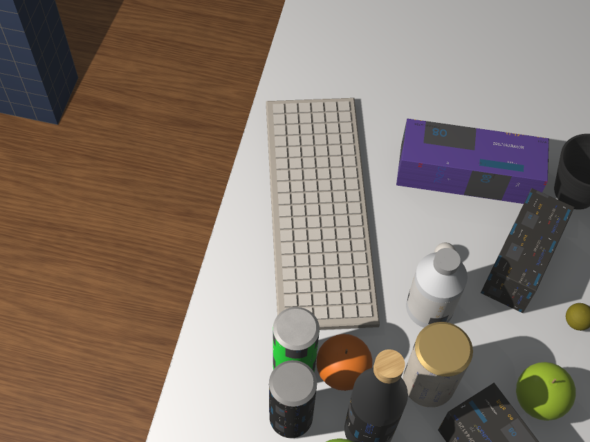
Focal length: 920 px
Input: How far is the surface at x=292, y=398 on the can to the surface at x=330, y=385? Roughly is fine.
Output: ~0.13 m
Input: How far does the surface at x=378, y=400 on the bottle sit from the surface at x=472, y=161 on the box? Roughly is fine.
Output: ~0.41 m
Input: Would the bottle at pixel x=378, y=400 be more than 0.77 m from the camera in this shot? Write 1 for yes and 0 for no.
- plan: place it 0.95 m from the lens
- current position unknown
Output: 1
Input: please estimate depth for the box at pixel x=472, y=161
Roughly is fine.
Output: ~1.23 m
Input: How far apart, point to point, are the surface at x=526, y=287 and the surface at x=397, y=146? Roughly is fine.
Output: ~0.3 m
